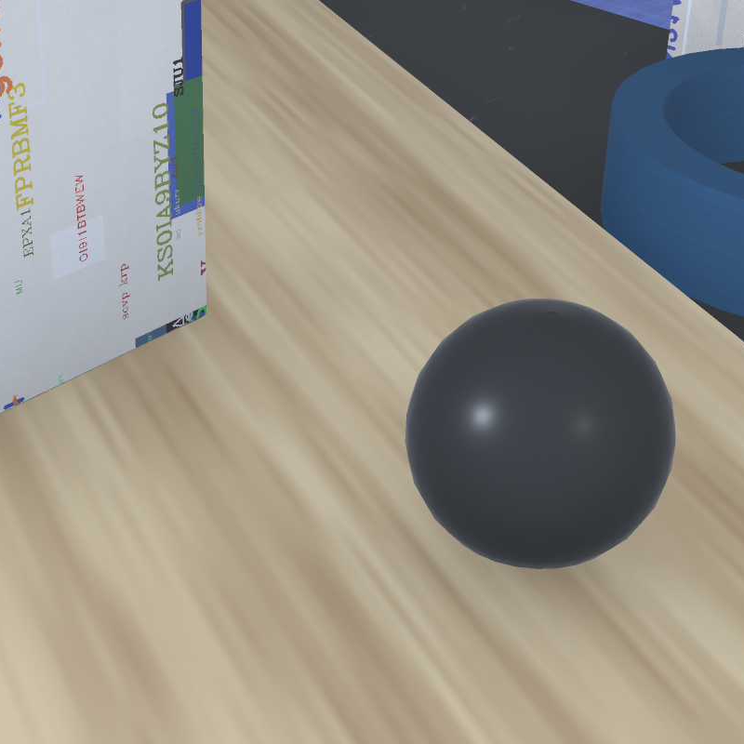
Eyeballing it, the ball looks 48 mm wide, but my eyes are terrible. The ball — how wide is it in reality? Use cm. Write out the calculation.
Depth ≈ 22.5 cm
Endpoints: (405, 433), (674, 433)
Size in pixels = 674 − 405 = 269 px
Focal length ≈ 1690 px
Actual size = depth × size in pixels / focal length = 22.5 × 269 / 1690 = 3.6 cm
